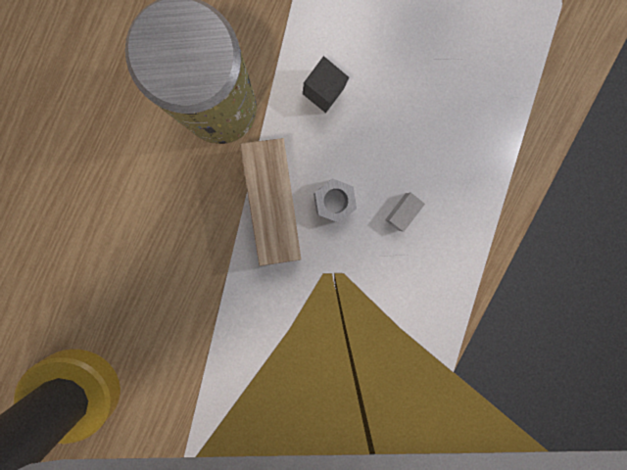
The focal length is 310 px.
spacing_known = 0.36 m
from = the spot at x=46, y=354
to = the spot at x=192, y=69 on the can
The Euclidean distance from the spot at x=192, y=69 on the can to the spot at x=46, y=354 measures 0.36 m.
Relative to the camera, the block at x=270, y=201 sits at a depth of 0.319 m.
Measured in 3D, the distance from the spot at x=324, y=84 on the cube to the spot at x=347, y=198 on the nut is 0.119 m.
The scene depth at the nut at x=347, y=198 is 0.342 m.
